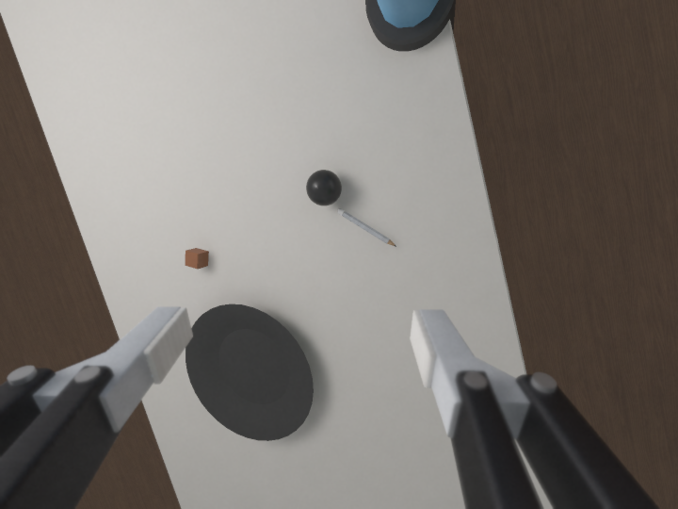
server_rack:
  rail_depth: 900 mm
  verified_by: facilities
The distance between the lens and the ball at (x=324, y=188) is 352 mm.
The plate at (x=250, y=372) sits 485 mm from the camera.
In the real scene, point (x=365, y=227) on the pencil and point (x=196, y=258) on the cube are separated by 254 mm, point to point.
